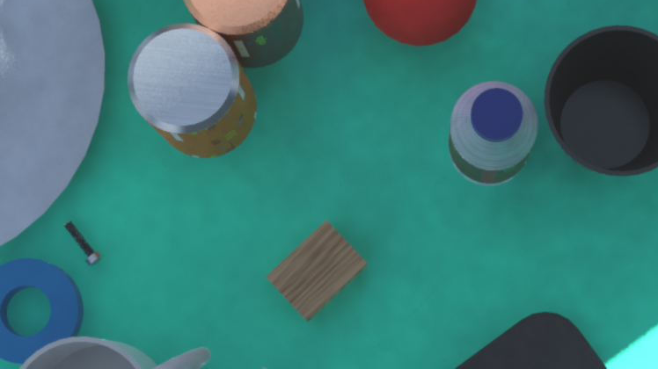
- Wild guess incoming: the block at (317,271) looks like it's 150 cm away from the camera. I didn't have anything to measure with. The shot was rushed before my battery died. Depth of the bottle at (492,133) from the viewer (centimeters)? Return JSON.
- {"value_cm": 106.4}
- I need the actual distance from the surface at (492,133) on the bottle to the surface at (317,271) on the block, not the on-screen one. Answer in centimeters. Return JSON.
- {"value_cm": 17.4}
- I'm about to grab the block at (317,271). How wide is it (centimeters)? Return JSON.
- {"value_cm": 5.1}
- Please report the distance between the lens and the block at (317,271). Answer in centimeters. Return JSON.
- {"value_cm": 116.8}
